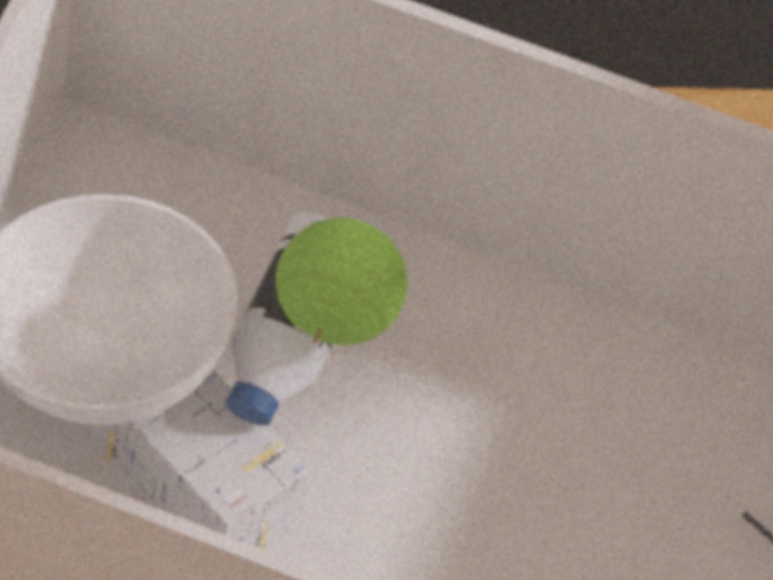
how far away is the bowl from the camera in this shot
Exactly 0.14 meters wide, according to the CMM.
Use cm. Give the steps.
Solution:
Actual size ≈ 14.0 cm (from the question)
Opposite edges: (14, 393), (188, 219)
Size in the image = √((188 - 14)² + (393 - 219)²) = 246 px
Focal length ≈ 4700 px
Depth = focal length · actual size / size in the image = 4700 · 14.0 / 246 = 267.5 cm
